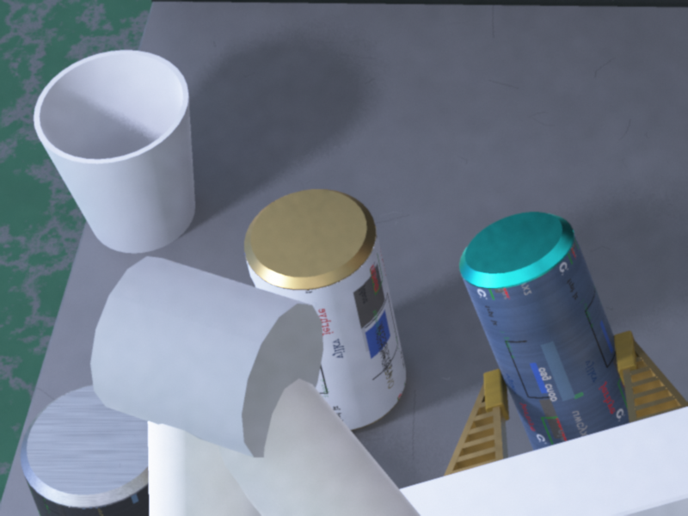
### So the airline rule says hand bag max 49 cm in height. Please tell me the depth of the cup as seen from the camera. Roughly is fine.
about 156 cm

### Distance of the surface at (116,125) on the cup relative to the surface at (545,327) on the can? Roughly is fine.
about 42 cm

